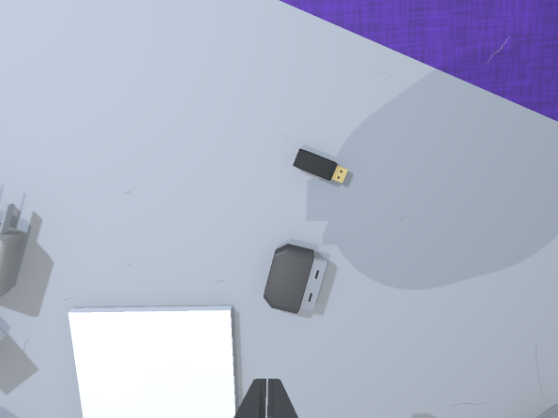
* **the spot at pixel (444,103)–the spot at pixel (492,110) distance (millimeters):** 26
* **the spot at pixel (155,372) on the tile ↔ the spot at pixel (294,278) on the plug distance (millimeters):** 106
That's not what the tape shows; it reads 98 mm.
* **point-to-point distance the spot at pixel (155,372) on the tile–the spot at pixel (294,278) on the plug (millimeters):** 98
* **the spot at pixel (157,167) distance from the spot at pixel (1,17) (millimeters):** 101
